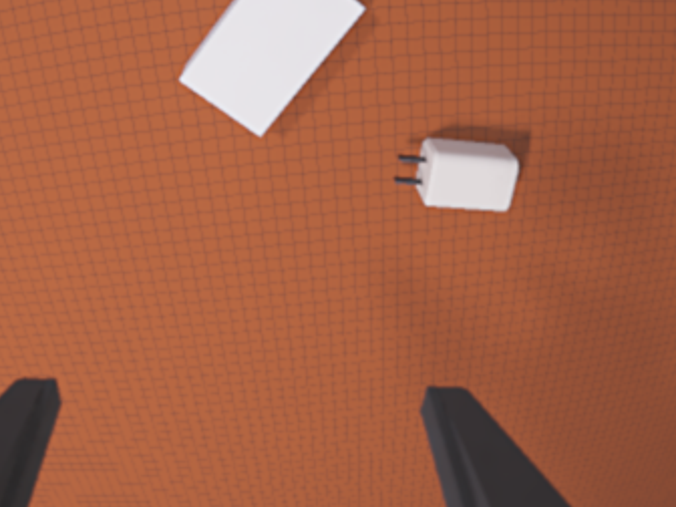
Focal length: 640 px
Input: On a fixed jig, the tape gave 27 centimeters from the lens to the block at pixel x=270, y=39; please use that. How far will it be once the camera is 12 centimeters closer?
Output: 15 centimeters
